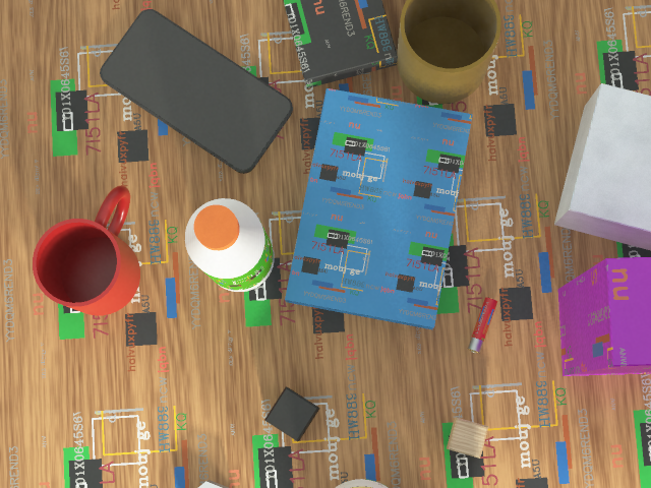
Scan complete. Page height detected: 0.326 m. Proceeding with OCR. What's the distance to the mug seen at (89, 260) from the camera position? Approx. 1.002 m.
